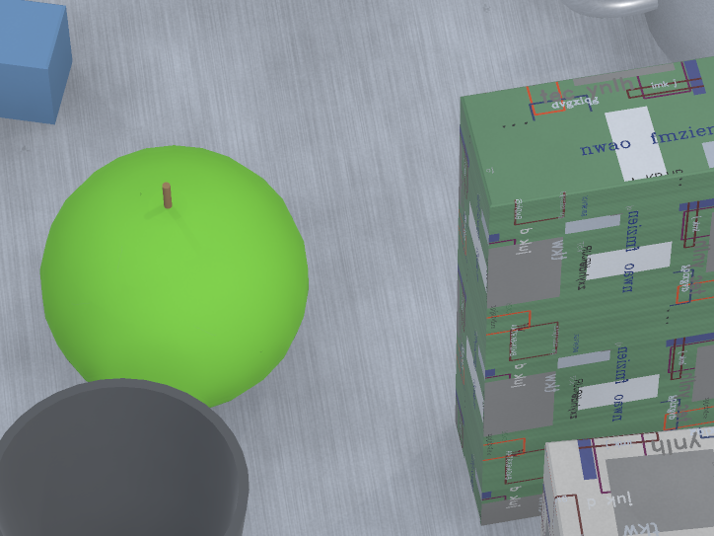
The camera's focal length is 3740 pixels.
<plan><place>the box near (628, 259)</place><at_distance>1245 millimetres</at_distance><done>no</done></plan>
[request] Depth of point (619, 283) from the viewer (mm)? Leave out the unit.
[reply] 1071
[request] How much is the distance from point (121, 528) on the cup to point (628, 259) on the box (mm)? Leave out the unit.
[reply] 185
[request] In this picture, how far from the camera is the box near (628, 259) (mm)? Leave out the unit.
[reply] 1062
